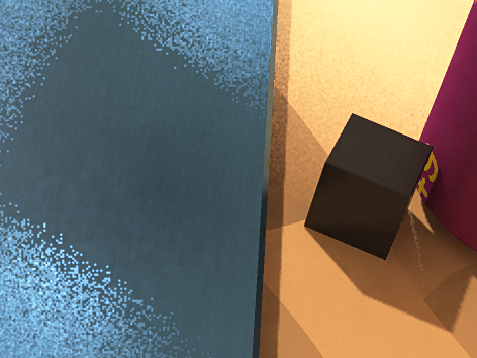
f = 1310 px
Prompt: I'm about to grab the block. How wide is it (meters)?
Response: 0.025 meters

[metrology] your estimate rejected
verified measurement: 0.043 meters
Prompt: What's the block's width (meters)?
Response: 0.043 meters

